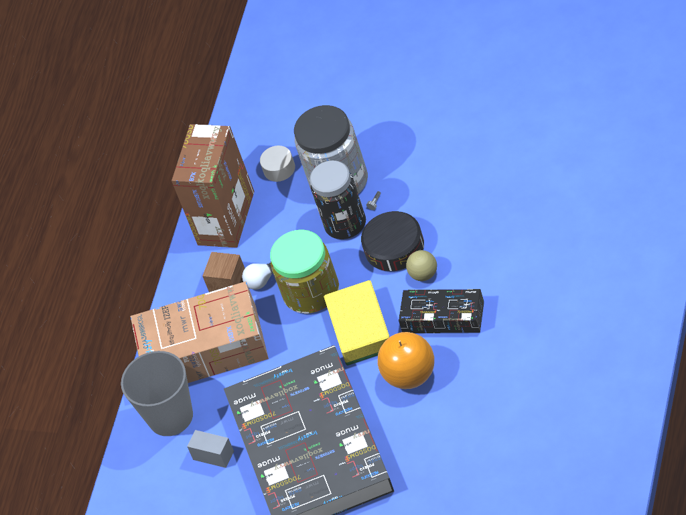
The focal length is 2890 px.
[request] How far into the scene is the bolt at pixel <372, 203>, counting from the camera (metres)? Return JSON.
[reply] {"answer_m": 4.1}
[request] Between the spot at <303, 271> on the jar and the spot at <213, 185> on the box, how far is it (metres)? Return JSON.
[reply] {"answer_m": 0.2}
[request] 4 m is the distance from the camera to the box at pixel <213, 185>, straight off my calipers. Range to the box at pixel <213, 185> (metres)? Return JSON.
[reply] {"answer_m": 4}
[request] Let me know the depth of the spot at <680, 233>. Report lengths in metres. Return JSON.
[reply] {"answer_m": 4}
